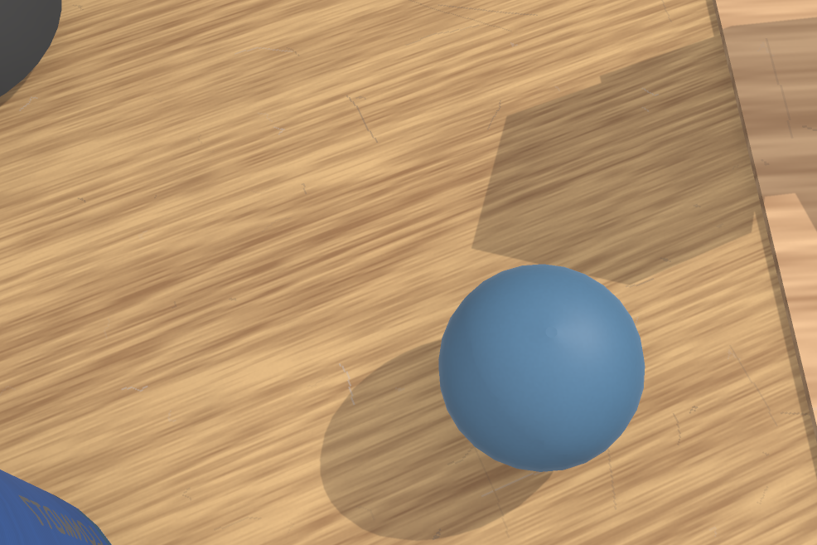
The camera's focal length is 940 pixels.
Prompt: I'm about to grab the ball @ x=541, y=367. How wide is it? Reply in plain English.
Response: Close to 41 mm.

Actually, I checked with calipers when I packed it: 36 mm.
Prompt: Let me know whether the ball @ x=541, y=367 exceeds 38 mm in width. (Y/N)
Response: N

